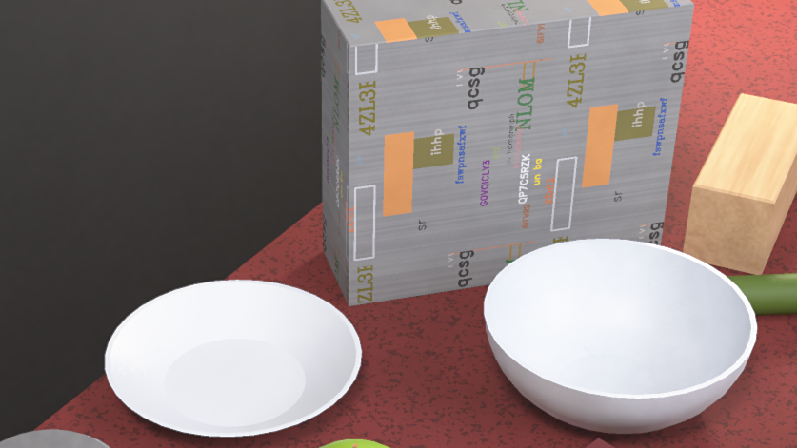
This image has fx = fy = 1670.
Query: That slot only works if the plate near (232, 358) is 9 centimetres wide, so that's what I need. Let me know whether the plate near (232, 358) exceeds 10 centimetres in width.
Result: yep
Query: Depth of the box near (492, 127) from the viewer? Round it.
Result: The box near (492, 127) sits about 98 centimetres away.
